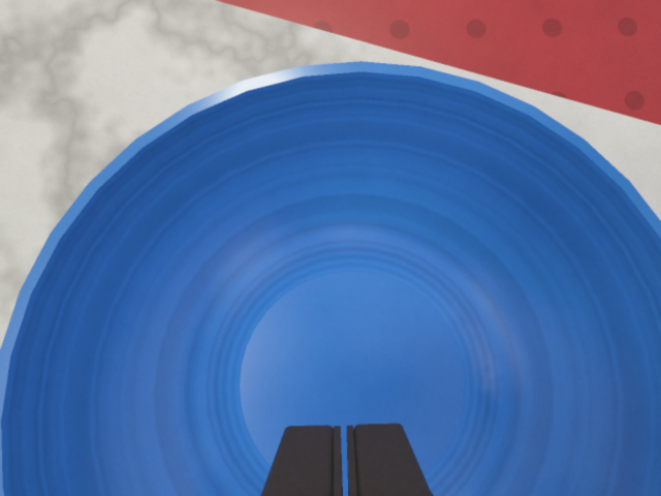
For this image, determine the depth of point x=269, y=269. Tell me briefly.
18 centimeters from the camera.
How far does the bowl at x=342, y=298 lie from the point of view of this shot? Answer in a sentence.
The depth is 18 centimeters.
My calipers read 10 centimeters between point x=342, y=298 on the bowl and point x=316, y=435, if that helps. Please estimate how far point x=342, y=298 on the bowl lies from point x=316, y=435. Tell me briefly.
According to the information above, 10 centimeters.
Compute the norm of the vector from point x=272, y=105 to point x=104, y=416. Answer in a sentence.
It comes to 11 centimeters.
